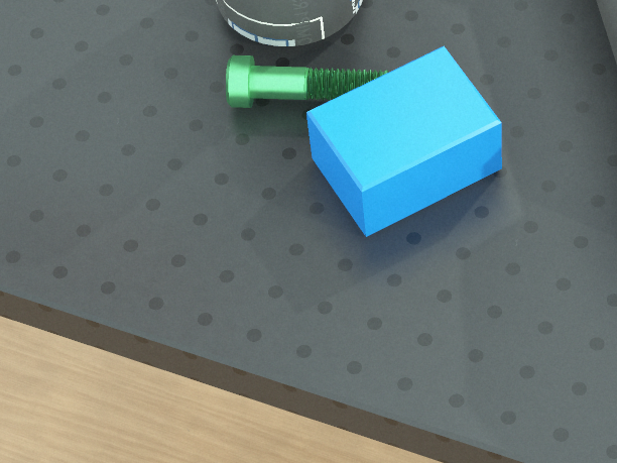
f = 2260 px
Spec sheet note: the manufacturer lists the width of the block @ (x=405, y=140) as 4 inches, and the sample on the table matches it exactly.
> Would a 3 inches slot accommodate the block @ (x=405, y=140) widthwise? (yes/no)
no
